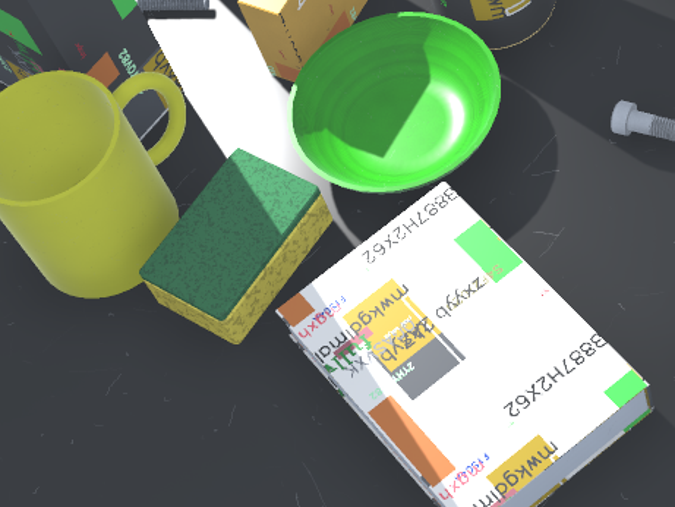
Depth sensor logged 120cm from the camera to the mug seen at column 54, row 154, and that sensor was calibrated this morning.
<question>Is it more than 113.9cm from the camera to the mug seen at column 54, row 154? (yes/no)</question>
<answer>Yes.</answer>
